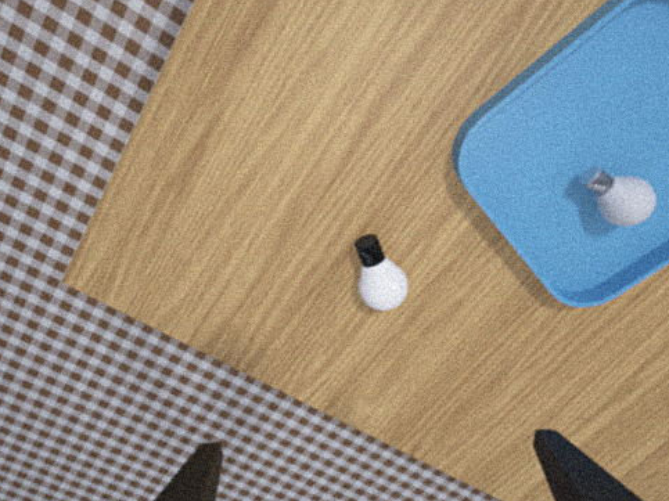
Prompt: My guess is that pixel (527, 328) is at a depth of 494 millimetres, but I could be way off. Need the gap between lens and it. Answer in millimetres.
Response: 369 millimetres or so.

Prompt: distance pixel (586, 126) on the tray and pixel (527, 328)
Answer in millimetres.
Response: ~153 millimetres

